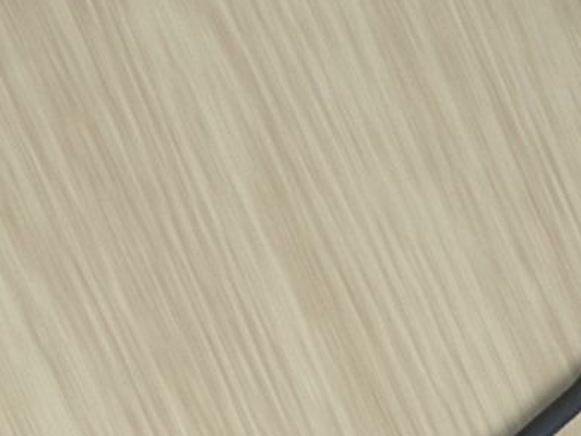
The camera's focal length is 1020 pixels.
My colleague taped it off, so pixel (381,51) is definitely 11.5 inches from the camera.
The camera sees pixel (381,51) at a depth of 11.5 inches.
